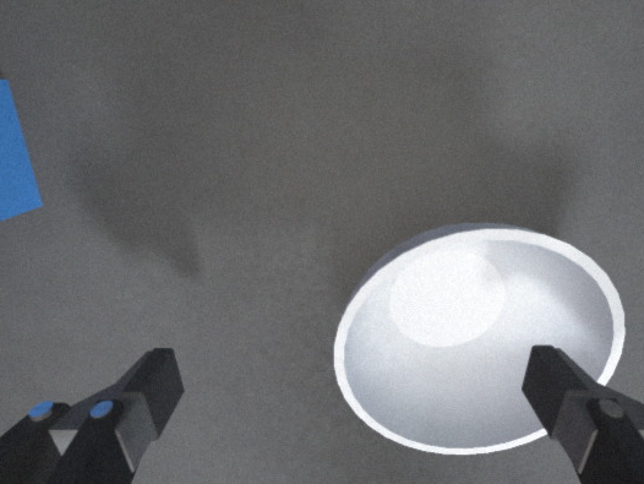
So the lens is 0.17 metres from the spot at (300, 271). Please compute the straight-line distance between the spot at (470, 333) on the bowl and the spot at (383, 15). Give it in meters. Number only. 0.152
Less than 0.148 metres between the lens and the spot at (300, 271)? no
